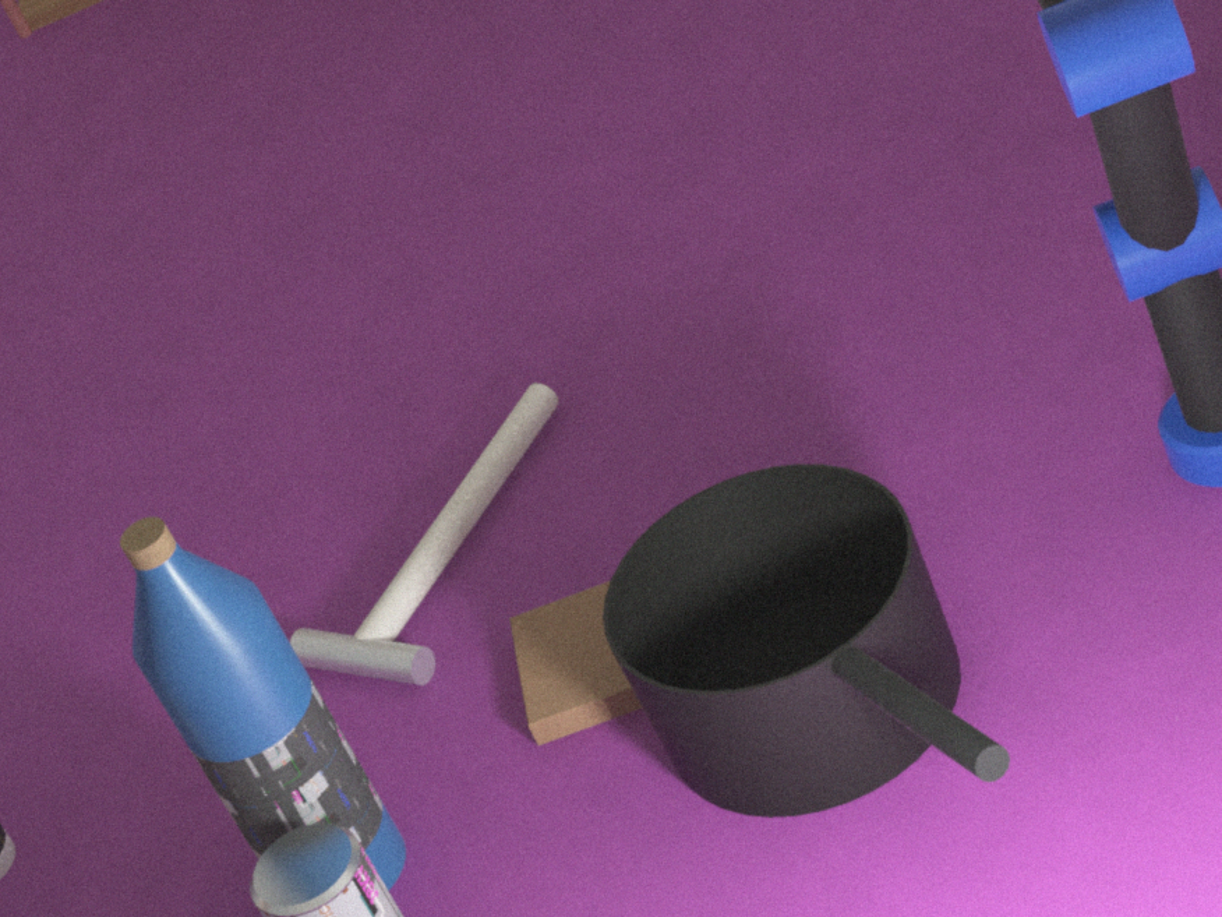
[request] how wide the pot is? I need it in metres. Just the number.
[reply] 0.19
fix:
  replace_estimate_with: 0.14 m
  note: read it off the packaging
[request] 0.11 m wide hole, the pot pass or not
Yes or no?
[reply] no
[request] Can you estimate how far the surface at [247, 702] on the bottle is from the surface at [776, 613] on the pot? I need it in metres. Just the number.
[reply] 0.28
